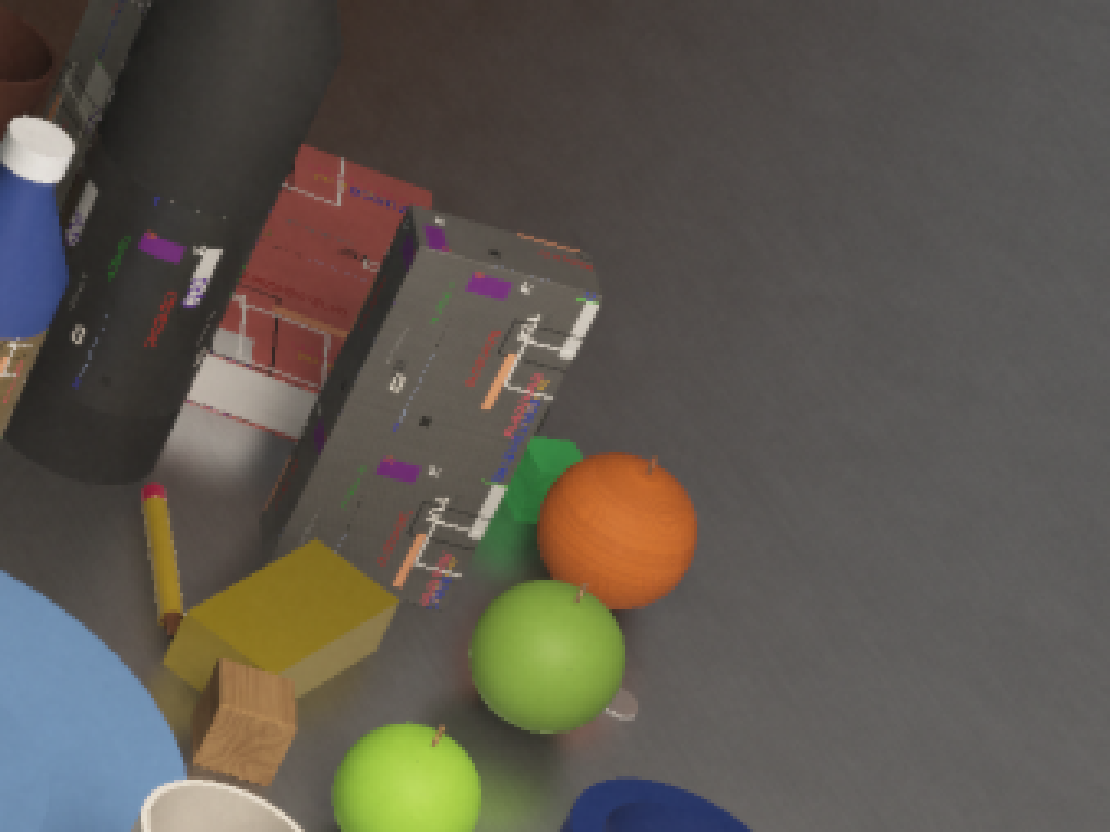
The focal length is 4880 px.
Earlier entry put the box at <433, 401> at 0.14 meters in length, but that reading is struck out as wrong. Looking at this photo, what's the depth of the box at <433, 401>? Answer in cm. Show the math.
Real size ≈ 17.7 cm
Opposite edges: (357, 564), (514, 233)
Size in the image = √((514 - 357)² + (564 - 233)²) = 366 px
Distance from the camera = focal length × real size / size in the image = 4880 × 17.7 / 366 = 236.0 cm
